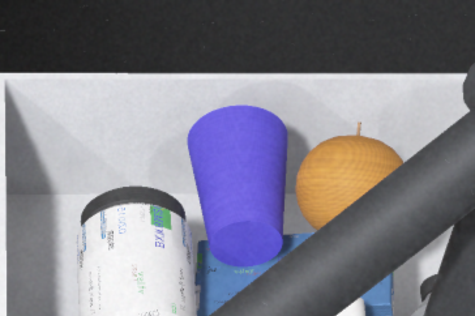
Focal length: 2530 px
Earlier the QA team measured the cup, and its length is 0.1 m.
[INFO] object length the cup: 0.1 m
